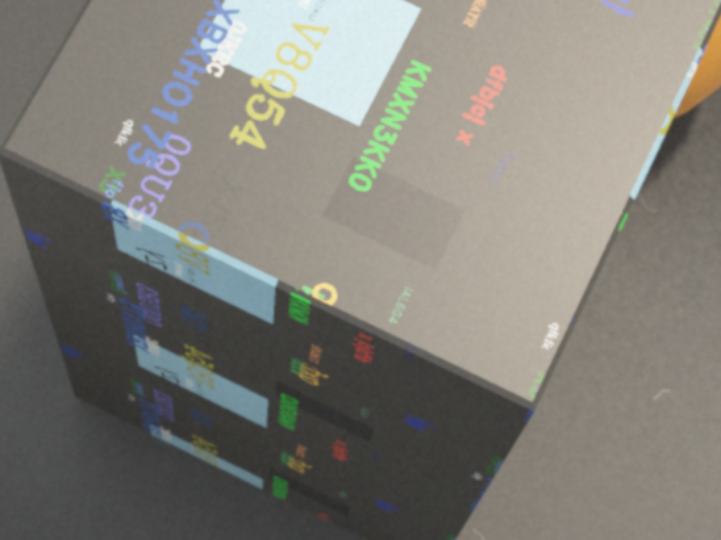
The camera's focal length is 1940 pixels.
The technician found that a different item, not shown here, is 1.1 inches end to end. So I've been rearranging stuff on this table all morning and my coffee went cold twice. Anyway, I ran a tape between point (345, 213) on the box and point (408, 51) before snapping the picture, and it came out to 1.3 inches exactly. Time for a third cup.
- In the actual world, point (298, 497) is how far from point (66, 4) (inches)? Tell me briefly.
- I get 6.1 inches.
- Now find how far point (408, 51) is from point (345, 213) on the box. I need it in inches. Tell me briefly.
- It's 1.3 inches.
